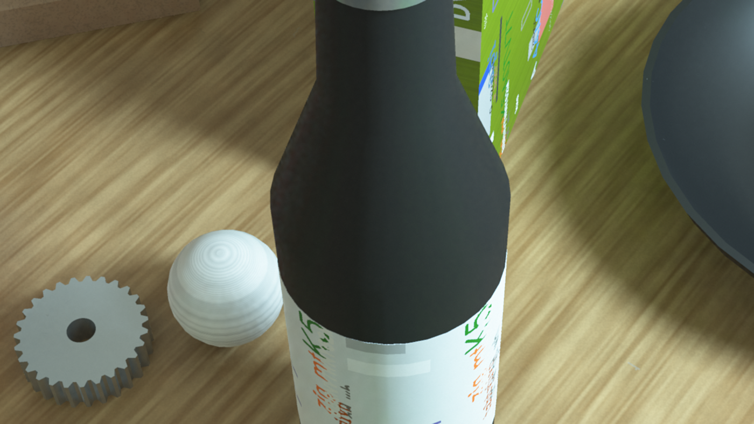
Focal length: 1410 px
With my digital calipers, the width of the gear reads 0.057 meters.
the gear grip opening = 0.057 meters
